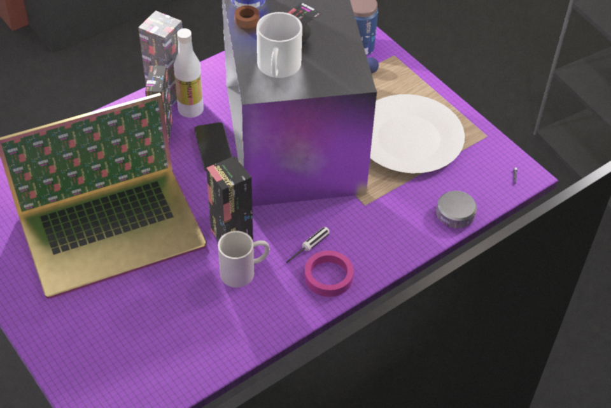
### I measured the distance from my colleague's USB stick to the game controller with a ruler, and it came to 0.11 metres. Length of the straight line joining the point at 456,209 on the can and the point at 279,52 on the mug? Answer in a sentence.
From the point at 456,209 on the can to the point at 279,52 on the mug it is 0.53 metres.

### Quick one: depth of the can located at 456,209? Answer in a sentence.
Along the camera's viewing axis, the can located at 456,209 is 2.2 metres out.

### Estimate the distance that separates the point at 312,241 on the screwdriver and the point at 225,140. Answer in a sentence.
The direct distance between the point at 312,241 on the screwdriver and the point at 225,140 works out to 0.36 metres.

